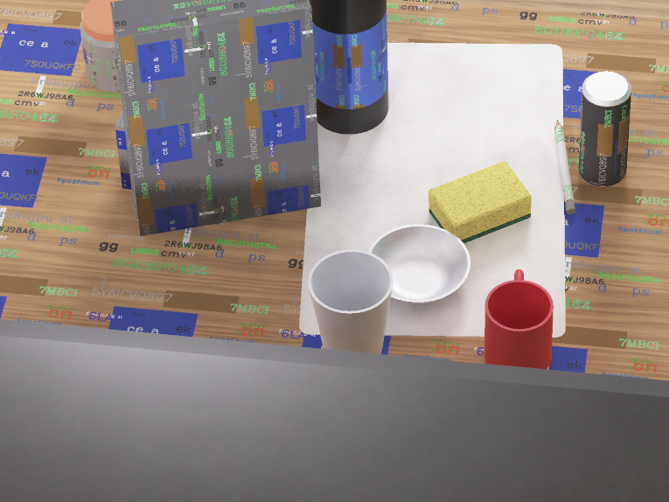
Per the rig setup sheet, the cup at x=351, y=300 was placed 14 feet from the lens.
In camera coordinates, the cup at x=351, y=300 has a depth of 14 feet.
